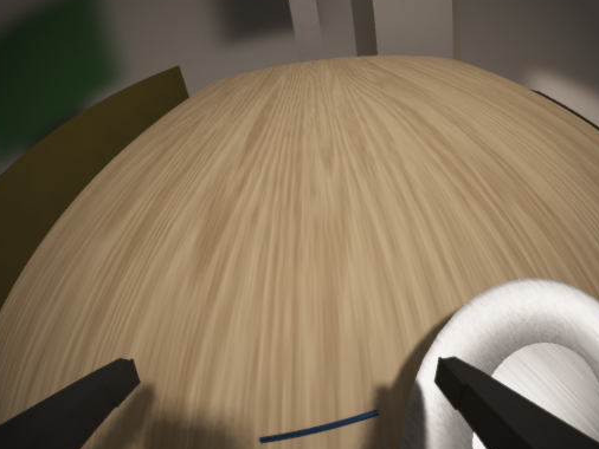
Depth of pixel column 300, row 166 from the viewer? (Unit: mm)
261mm
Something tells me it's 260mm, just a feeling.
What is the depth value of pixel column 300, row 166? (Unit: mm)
261mm
